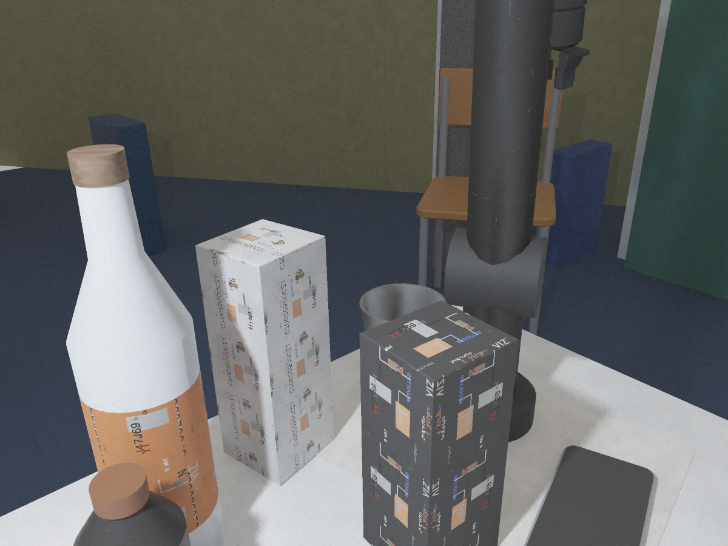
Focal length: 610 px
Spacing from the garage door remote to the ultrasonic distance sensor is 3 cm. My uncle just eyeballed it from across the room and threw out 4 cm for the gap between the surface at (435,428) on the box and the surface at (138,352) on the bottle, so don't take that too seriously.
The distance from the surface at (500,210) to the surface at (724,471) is 30 cm.
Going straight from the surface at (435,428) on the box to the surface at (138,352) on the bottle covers 18 cm.
